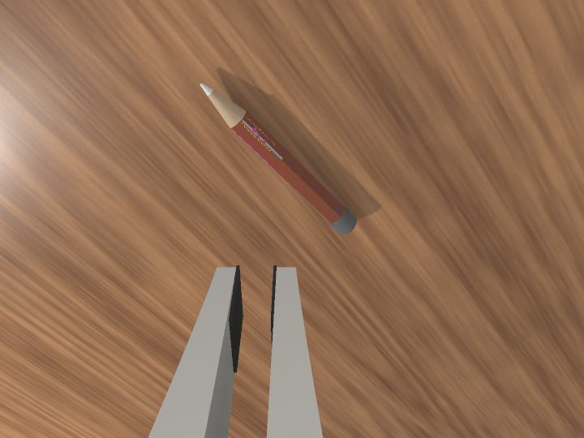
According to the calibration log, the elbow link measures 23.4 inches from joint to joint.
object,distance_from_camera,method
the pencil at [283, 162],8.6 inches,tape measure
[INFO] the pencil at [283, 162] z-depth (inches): 8.6
